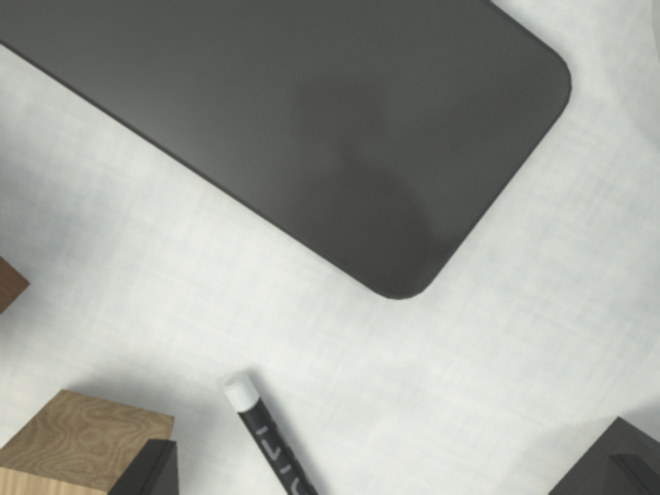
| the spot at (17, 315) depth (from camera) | 15.6 centimeters |
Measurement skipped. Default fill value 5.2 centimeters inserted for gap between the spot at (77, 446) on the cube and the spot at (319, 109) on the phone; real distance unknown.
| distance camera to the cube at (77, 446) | 14.1 centimeters |
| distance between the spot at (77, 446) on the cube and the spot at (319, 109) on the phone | 11 centimeters |
